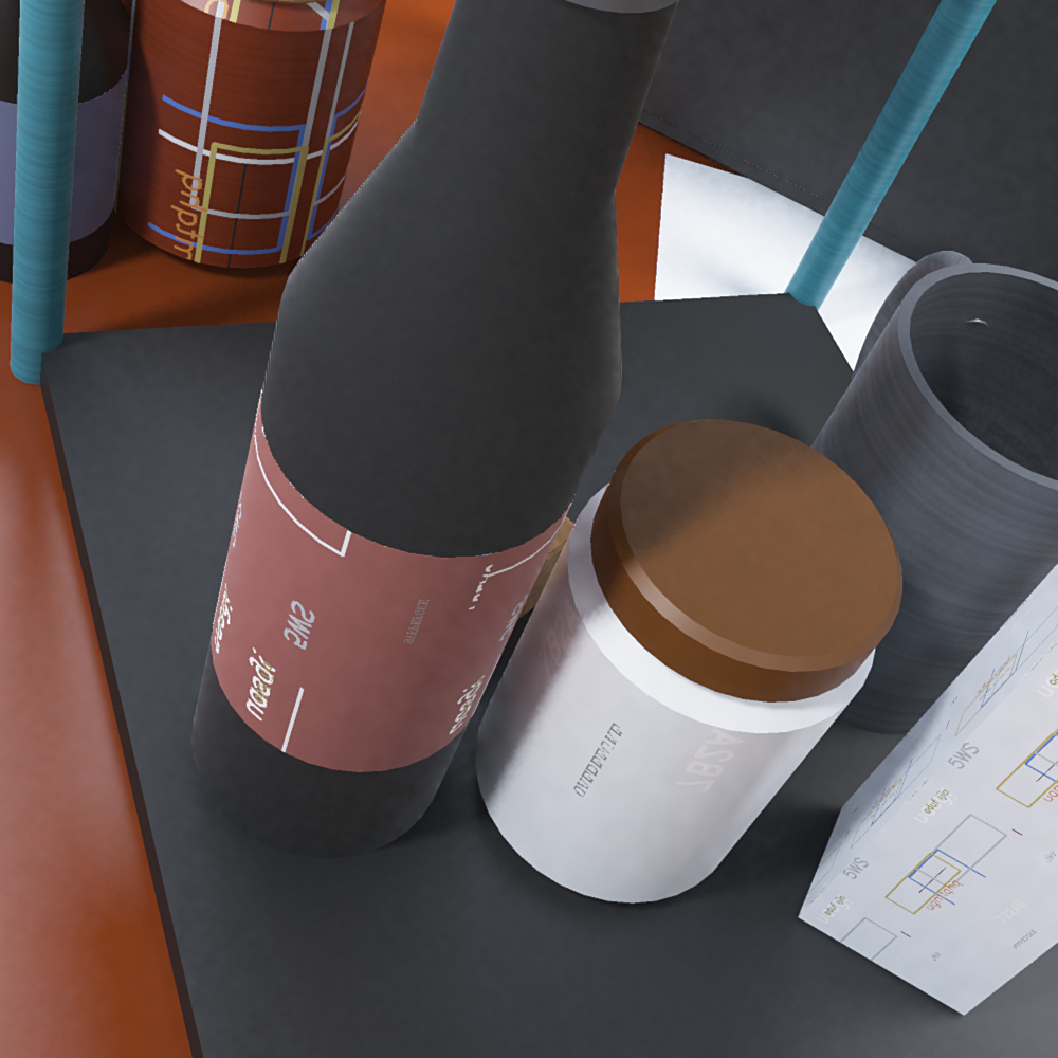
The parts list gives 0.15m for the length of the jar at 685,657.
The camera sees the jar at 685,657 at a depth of 0.39m.
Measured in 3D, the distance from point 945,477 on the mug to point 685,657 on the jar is 0.12m.
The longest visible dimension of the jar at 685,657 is 0.15m.
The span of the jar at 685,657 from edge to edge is 0.08m.
